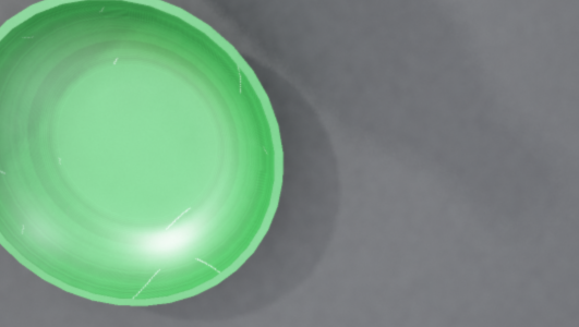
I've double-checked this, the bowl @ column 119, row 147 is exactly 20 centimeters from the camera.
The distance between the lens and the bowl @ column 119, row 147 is 20 centimeters.
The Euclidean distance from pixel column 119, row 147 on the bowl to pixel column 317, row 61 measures 7 centimeters.
